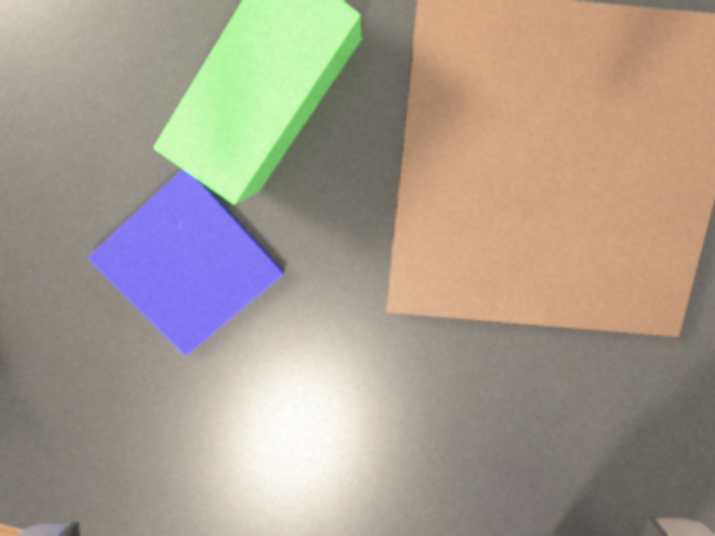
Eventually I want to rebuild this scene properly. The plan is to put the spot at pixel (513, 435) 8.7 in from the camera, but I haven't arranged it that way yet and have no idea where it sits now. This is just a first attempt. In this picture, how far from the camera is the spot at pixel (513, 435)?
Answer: 7.5 in.
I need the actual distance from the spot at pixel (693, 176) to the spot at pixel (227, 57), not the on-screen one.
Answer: 5.7 in.
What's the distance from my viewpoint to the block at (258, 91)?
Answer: 5.2 in.
